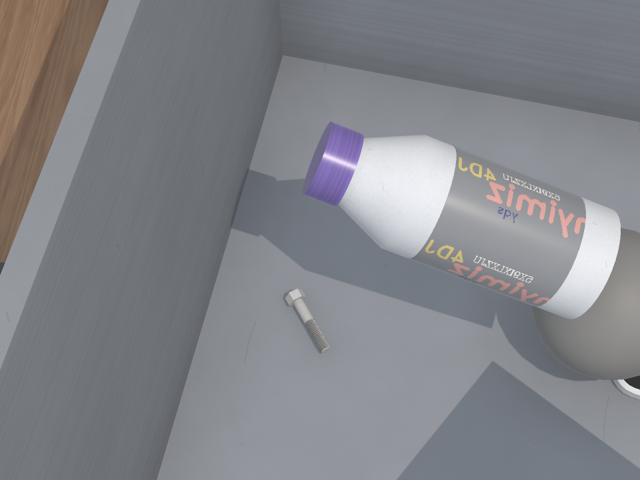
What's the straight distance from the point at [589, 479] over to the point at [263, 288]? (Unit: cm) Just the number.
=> 17.1
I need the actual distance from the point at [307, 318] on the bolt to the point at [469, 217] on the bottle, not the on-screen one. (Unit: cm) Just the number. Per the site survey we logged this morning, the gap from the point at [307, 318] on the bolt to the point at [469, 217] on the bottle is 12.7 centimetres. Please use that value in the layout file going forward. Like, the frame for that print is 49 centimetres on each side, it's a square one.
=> 12.7
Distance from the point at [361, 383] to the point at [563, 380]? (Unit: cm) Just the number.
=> 9.3
